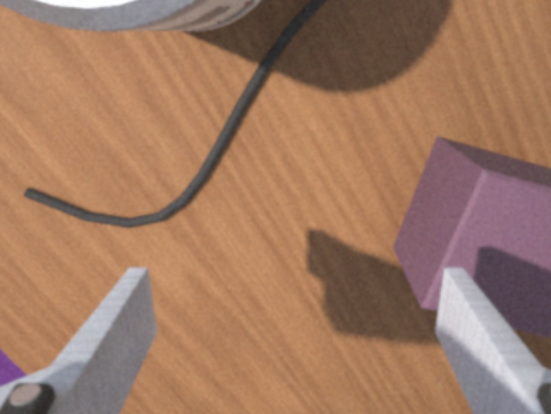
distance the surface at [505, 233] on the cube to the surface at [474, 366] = 7 cm
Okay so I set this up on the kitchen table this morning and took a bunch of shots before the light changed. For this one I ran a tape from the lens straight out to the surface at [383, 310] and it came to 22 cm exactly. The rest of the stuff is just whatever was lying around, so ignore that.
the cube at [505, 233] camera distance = 15 cm
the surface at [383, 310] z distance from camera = 22 cm
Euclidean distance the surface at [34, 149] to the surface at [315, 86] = 12 cm
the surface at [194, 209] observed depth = 20 cm
